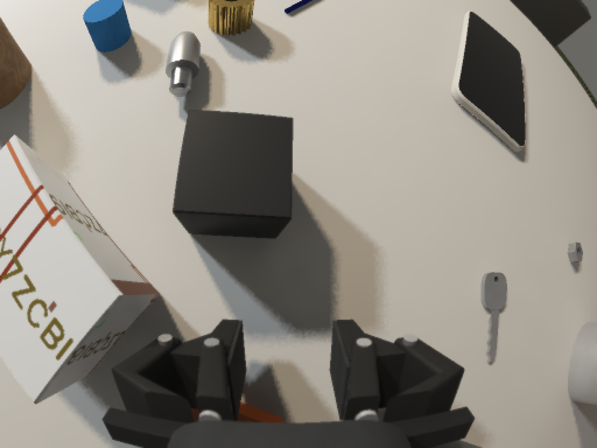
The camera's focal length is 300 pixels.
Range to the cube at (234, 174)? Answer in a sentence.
I'd say 9.2 centimeters.
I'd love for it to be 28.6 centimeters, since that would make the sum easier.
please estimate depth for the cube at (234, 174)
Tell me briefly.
Looks like 9.2 centimeters.
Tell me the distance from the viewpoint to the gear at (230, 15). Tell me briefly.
Maybe 13.3 centimeters.
